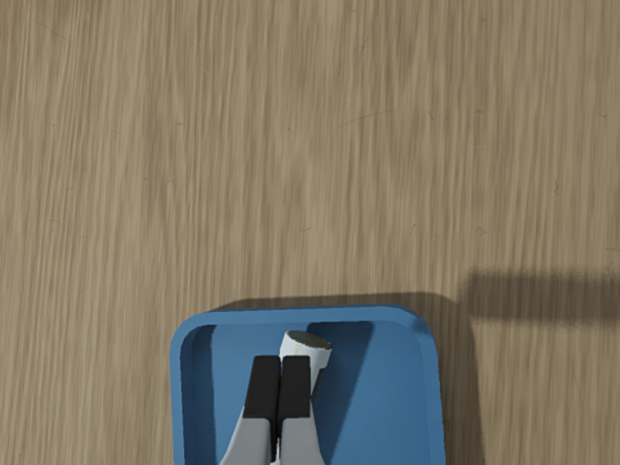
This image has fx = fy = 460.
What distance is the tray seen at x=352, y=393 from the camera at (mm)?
200
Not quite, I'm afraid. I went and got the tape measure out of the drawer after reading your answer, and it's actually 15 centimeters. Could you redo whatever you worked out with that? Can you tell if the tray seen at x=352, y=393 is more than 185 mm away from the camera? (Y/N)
N.
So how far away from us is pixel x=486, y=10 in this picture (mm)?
146
